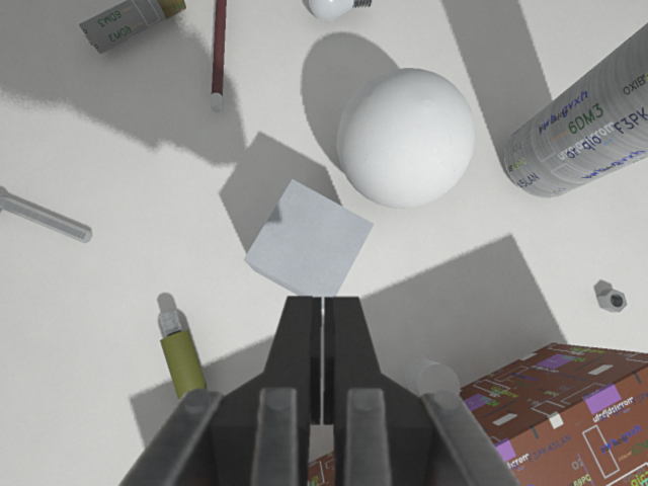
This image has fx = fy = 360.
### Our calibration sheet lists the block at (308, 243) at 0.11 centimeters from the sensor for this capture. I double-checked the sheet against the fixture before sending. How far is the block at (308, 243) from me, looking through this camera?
That 0.11 centimeters doesn't fit this picture. I'd estimate 17.6 centimeters.

